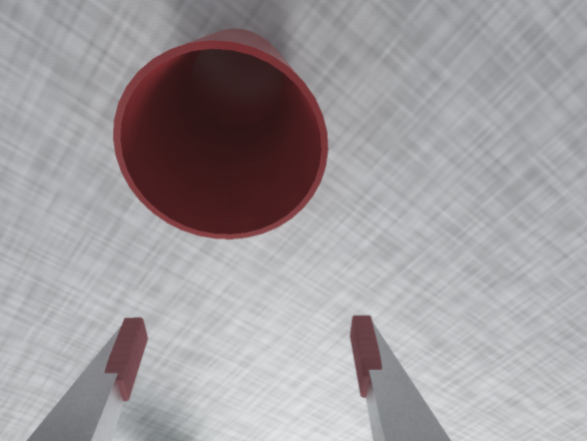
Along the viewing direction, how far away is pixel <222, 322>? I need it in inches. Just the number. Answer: 15.6
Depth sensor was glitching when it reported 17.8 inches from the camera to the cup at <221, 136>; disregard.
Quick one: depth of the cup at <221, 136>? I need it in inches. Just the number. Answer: 11
